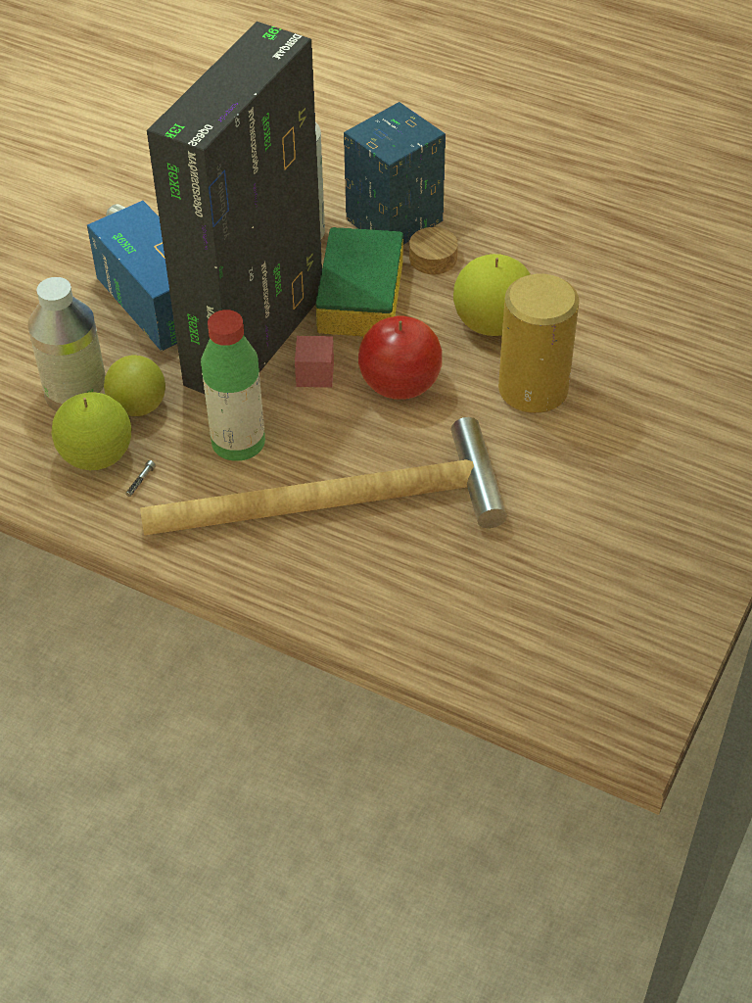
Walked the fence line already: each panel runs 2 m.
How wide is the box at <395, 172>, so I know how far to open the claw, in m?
0.1 m.
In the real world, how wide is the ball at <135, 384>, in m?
0.06 m.
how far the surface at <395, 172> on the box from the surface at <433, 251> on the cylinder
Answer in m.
0.09 m.
